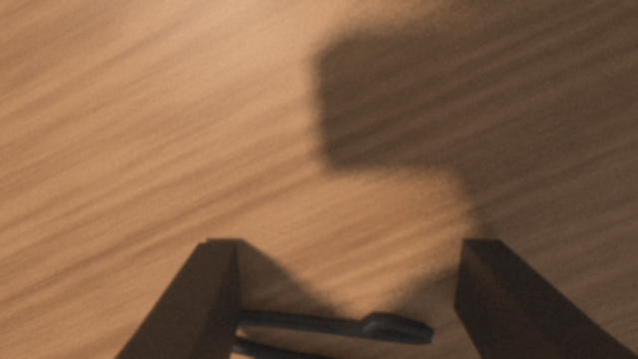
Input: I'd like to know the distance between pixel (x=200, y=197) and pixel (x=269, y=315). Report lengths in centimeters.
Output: around 3.6 centimeters
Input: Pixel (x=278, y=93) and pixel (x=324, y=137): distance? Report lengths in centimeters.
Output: around 1.4 centimeters
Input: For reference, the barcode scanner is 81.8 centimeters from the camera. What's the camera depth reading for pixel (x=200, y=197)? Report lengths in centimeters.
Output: around 8.7 centimeters
